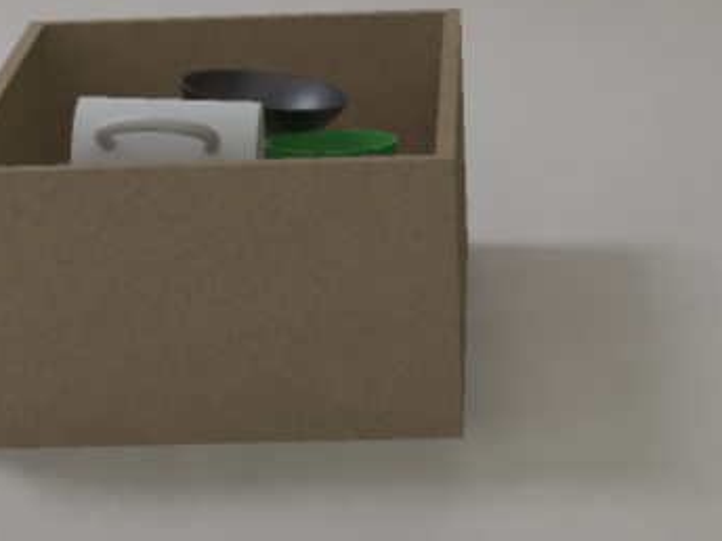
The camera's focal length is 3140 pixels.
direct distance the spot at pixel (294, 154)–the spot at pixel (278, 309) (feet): 0.5
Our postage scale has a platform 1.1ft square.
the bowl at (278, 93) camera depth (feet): 6.9
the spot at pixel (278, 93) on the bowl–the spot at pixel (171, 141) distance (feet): 0.7
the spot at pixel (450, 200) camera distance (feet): 5.9
